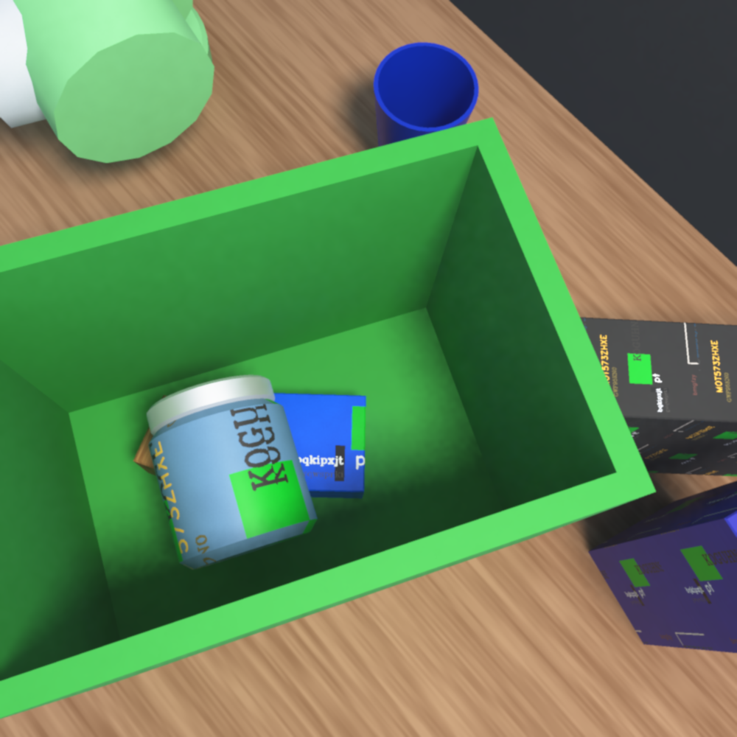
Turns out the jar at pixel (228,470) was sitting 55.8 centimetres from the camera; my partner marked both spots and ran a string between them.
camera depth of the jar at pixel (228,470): 55.8 centimetres
